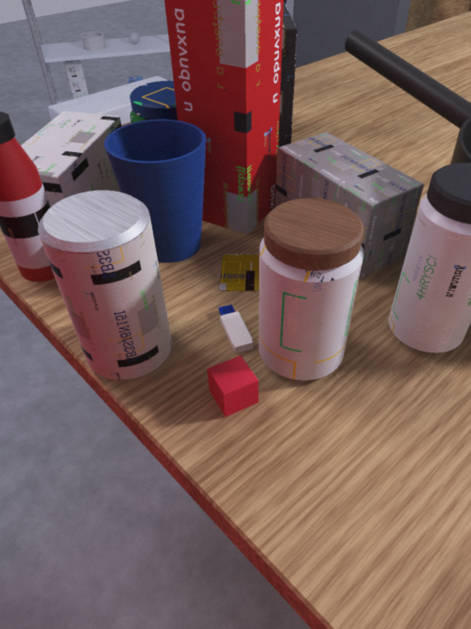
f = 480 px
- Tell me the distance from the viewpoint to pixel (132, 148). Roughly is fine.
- Approx. 45 centimetres.
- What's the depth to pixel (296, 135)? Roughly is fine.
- Approx. 67 centimetres.
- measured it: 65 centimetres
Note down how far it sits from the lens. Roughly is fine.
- 65 centimetres.
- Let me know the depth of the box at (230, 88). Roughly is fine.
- Approx. 40 centimetres.
